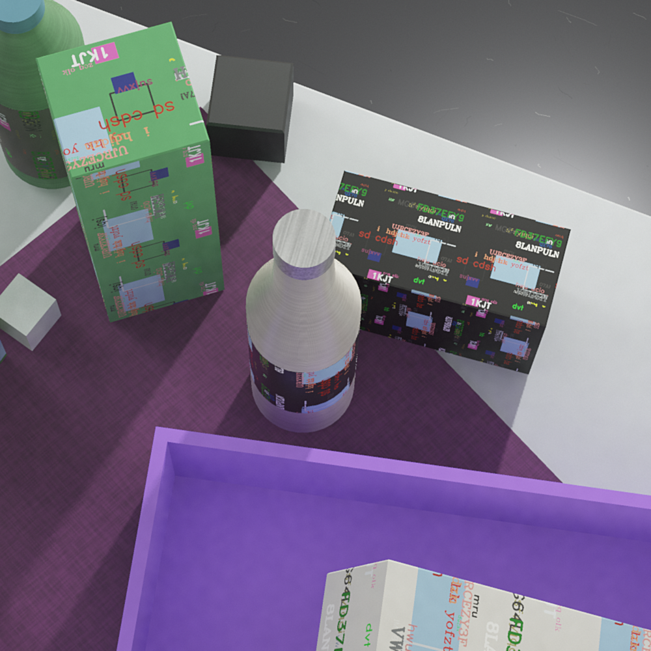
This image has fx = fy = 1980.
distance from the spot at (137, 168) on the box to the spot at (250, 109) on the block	199 mm
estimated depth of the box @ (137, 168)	980 mm
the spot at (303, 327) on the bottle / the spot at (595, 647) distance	228 mm
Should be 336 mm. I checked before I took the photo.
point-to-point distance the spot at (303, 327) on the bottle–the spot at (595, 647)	336 mm
